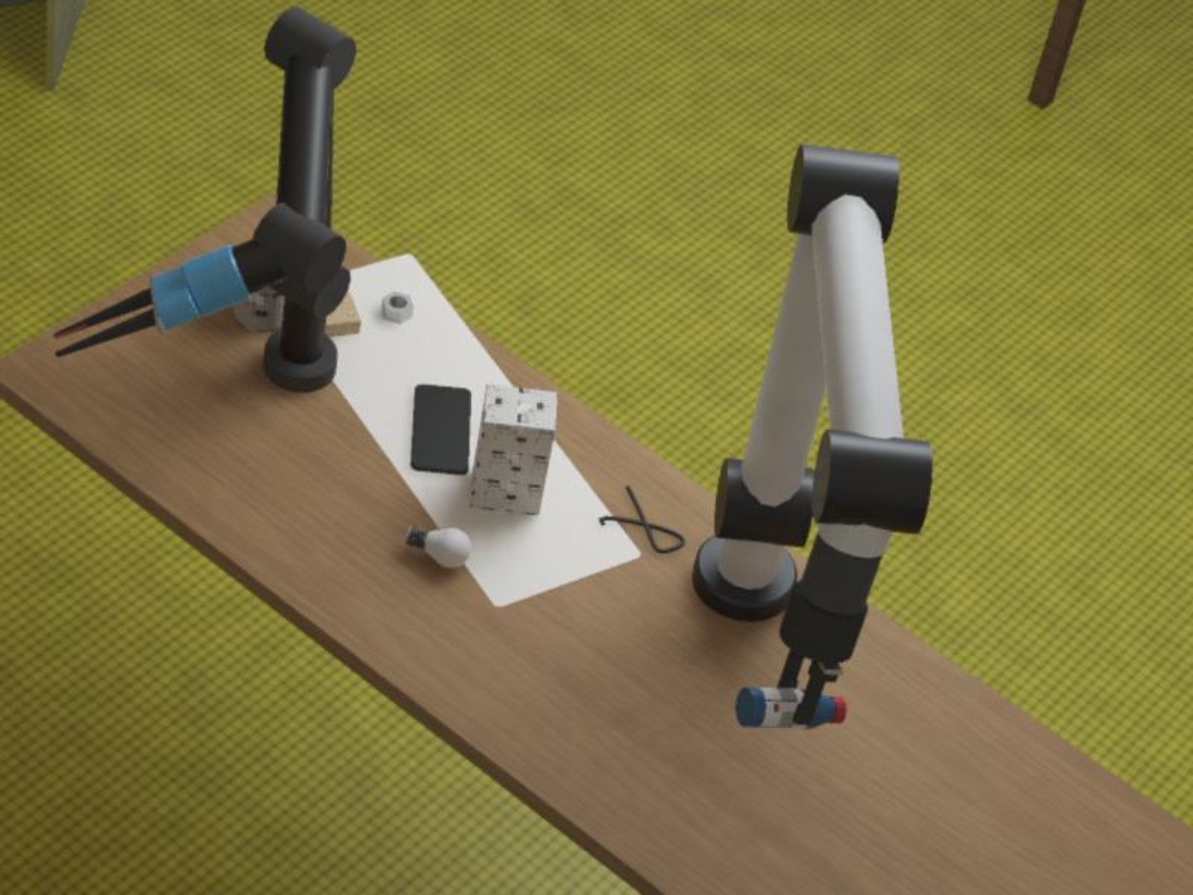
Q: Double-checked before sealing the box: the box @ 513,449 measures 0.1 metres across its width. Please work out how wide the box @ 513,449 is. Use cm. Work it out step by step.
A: Physical span: about 10.0 cm (given)
No estimate is needed, so the answer is 10.0 cm.
